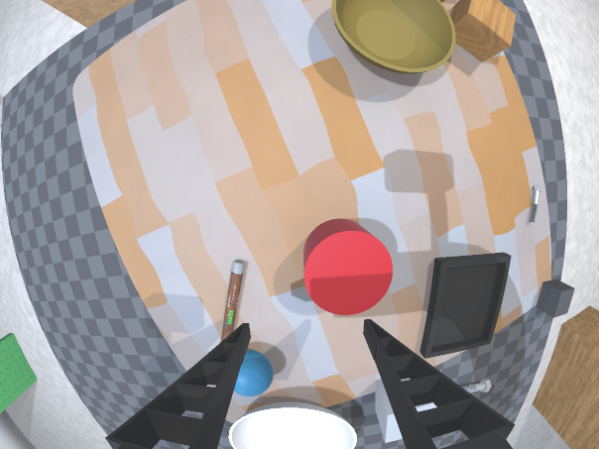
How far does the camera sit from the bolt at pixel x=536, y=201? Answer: 0.189 m
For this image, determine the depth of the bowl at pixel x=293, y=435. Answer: 0.239 m
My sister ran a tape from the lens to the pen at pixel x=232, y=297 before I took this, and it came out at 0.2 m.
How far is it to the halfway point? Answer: 0.1 m
